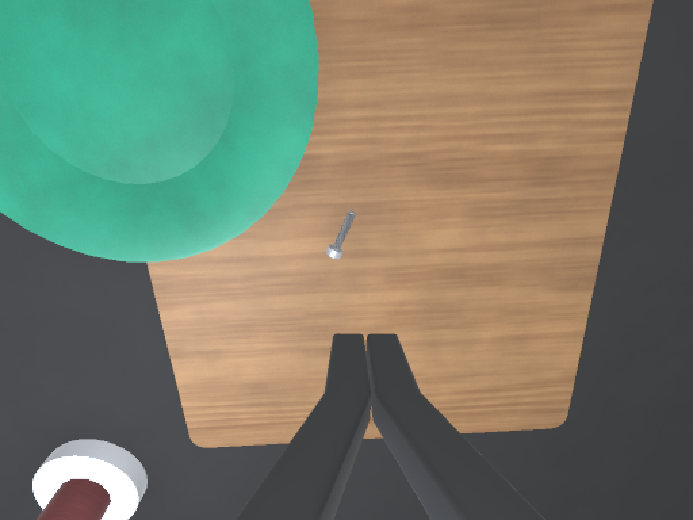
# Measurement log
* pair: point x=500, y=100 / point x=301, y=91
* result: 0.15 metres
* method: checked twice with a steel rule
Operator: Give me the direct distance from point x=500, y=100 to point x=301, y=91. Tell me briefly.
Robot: The distance from point x=500, y=100 to point x=301, y=91 is 0.15 metres.
